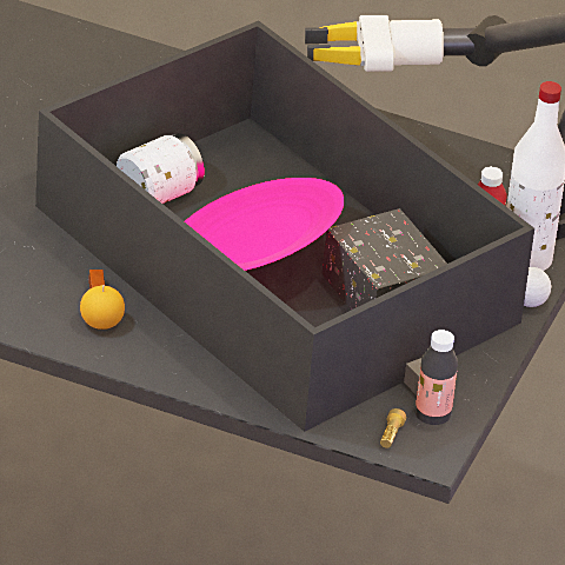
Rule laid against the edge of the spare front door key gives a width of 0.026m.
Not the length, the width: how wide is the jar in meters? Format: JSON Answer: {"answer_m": 0.11}
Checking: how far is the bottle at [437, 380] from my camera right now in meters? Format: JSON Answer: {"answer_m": 4.79}
